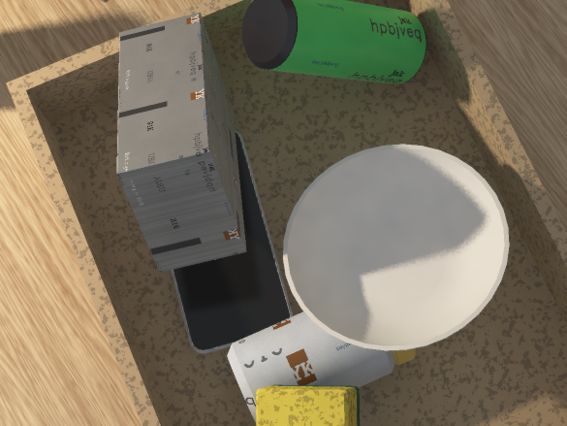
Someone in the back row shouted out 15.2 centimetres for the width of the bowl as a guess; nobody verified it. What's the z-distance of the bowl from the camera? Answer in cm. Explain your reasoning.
Physical span ≈ 14.4 cm
Edges: (283, 247), (508, 247)
Apparent span = 508 − 283 = 225 px
Focal length ≈ 1210 px
Depth = focal length × physical span / apparent span = 1210 × 14.4 / 225 = 77.4 cm
